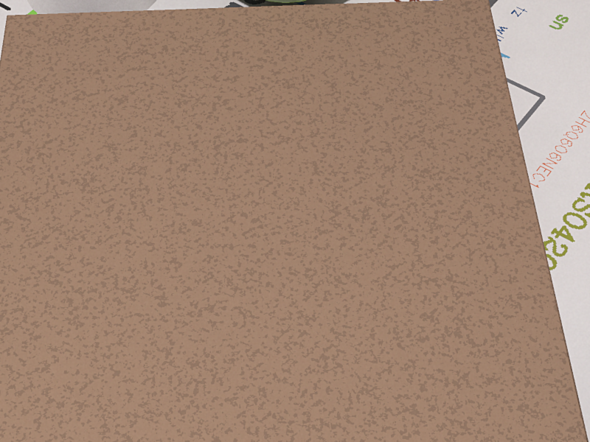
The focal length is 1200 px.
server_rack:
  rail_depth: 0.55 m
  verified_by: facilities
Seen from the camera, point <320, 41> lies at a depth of 0.52 m.
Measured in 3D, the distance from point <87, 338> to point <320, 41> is 0.17 m.
